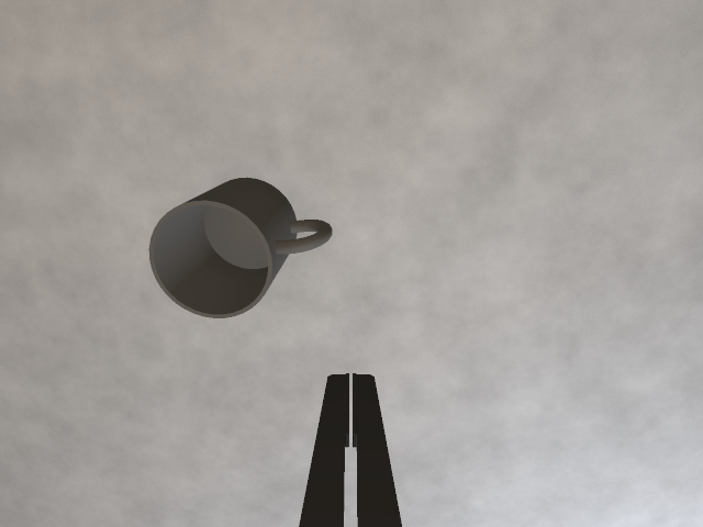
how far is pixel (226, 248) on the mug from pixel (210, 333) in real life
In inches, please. They're about 3.6 inches apart.
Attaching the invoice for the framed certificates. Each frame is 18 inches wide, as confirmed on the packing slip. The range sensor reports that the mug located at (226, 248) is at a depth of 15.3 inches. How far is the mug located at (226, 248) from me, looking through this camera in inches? You said it's 15.3 inches.
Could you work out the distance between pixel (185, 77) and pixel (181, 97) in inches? 0.6 inches
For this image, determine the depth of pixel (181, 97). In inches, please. 13.8 inches.
